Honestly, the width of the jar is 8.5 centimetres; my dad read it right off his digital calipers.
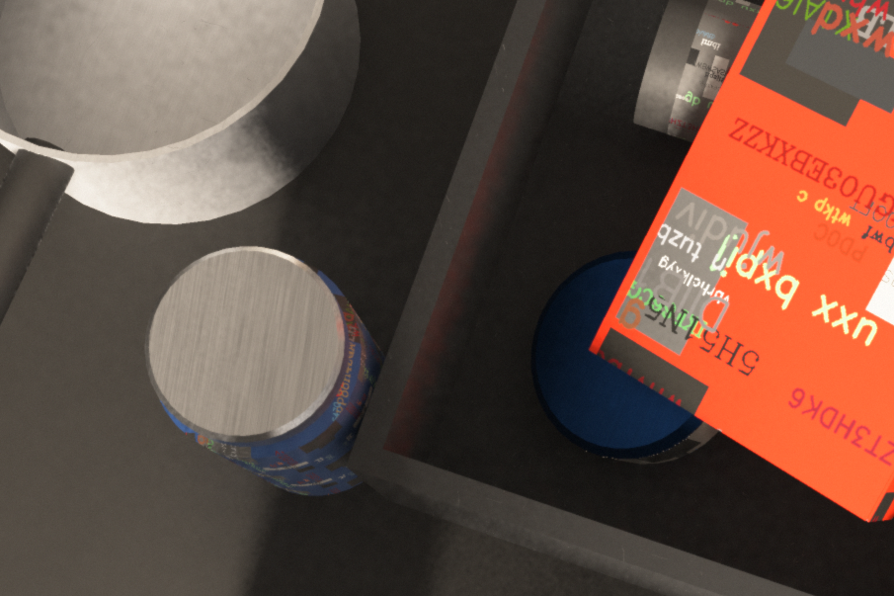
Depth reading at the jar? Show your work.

True size = 8.5 cm (from the question)
Opposite edges: (157, 300), (363, 414)
Size in pixels = sqrt((363 - 157)^2 + (414 - 300)^2) = 235 px
Focal length ≈ 1580 px
Distance from the camera = focal length * true size / size in pixels = 1580 * 8.5 / 235 = 57.1 cm
